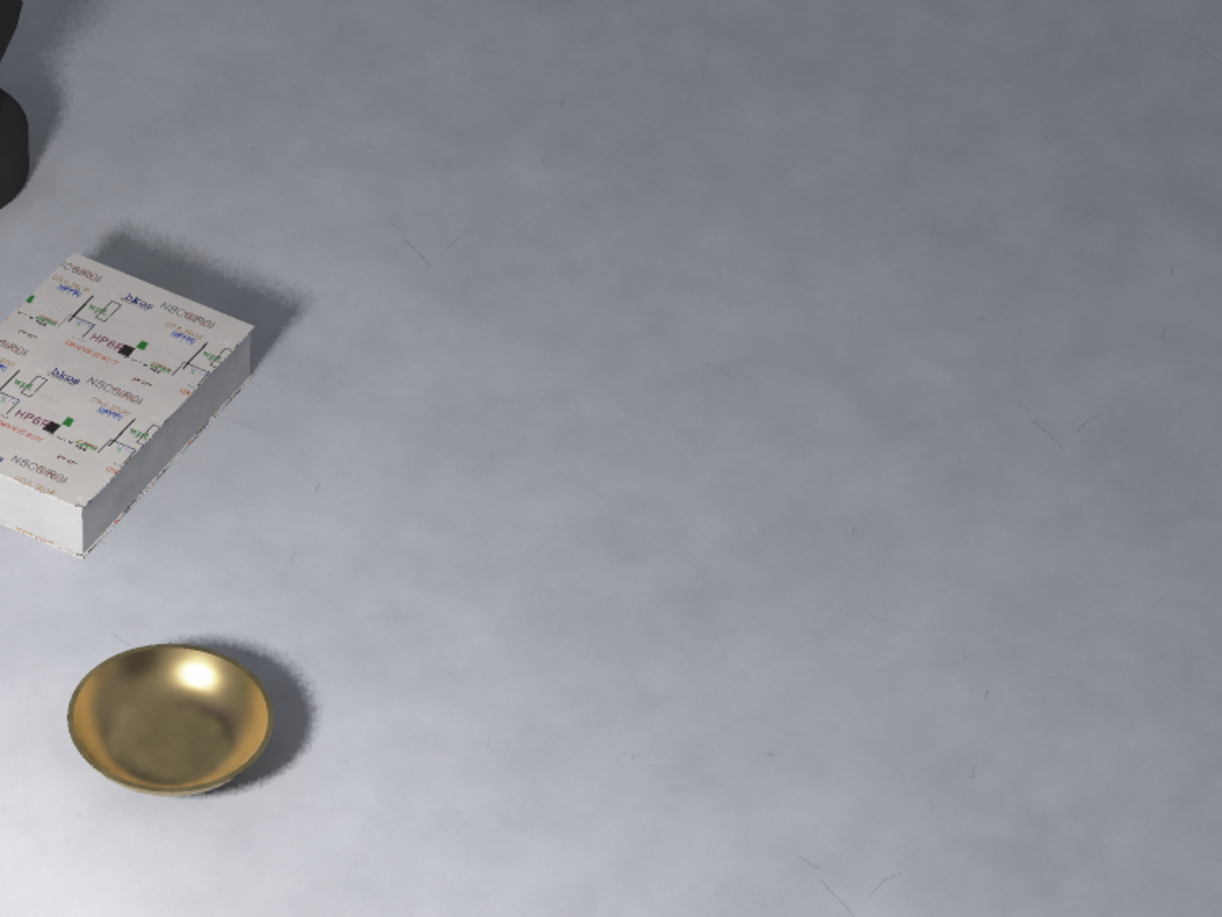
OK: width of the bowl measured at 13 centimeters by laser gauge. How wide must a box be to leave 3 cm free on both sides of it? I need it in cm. 19 cm.
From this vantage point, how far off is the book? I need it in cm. ~305 cm.
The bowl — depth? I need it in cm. ~287 cm.
